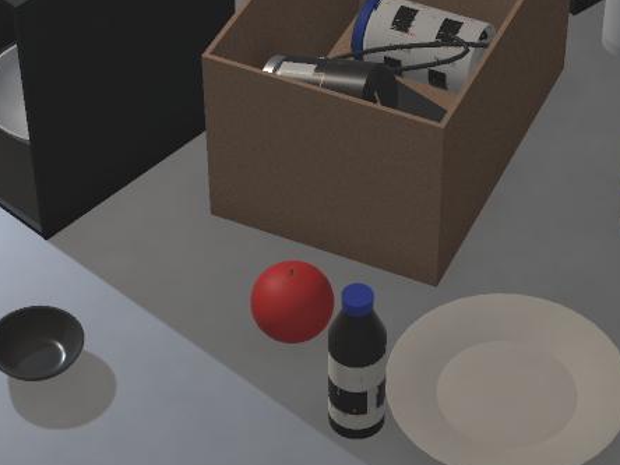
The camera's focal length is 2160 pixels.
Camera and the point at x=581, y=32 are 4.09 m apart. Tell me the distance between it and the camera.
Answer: 4.09 m
